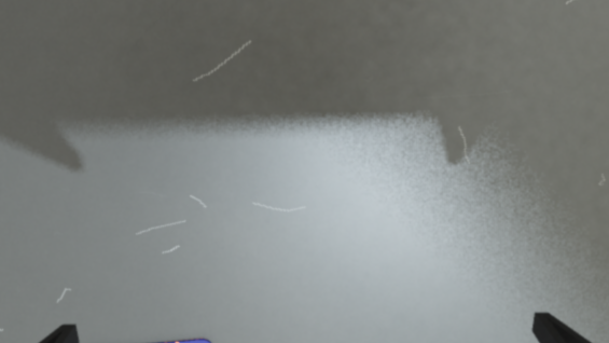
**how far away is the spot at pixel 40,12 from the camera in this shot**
~134 millimeters.

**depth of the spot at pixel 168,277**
~166 millimeters.

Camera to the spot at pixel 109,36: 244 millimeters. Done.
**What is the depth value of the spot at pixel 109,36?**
244 millimeters.

